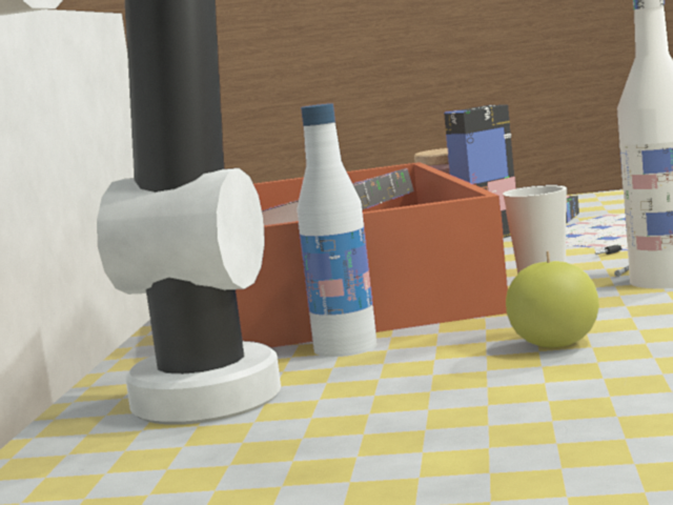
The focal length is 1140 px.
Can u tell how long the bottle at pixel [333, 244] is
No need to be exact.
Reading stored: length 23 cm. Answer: It's 23 cm, as stated.
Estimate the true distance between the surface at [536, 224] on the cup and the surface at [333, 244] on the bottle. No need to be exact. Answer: It comes to 24 cm.
